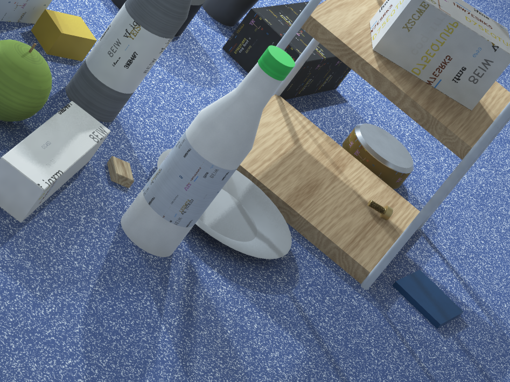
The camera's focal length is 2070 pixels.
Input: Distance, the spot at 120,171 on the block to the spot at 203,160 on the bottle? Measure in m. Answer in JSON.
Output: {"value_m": 0.15}
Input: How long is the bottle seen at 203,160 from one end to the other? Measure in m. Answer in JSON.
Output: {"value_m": 0.24}
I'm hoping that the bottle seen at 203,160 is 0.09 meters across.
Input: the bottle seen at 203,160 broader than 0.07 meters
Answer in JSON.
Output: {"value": false}
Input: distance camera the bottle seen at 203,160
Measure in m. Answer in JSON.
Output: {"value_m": 1.92}
